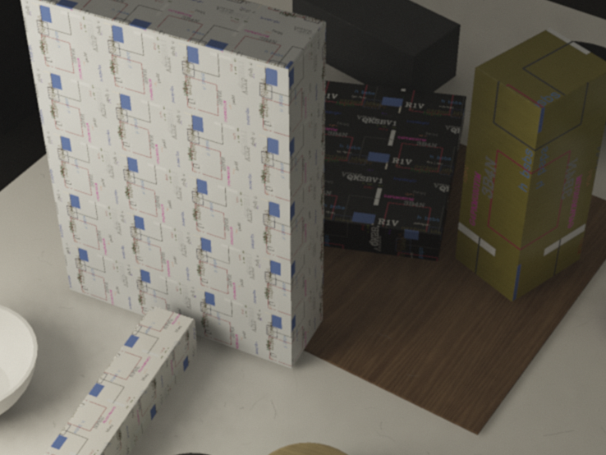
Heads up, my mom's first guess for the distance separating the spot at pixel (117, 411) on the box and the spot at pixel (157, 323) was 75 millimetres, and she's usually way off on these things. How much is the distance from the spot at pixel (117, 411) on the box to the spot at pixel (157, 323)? 93 millimetres
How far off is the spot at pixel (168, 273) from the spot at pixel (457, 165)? 325 millimetres
